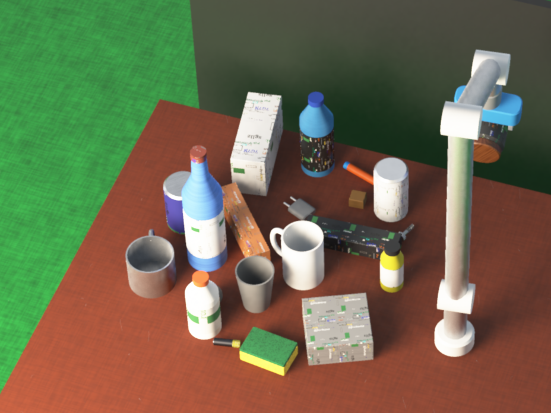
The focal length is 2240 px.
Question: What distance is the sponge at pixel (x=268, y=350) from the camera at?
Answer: 4.11 meters

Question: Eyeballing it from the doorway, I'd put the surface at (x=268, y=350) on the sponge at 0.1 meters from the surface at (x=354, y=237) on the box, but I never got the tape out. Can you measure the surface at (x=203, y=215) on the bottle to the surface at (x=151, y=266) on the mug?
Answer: 0.2 meters

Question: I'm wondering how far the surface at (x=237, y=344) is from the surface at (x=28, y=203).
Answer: 1.32 meters

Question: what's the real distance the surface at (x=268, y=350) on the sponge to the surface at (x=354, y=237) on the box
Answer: 0.31 meters

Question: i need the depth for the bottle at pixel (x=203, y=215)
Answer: 4.16 meters

